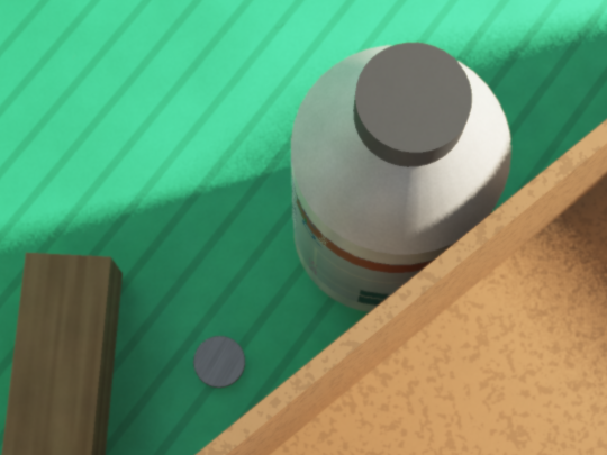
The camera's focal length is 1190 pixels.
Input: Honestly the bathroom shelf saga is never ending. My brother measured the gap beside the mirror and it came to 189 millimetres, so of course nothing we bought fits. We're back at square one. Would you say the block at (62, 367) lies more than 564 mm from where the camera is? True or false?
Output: false
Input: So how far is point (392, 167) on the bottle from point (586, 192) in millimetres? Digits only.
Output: 142
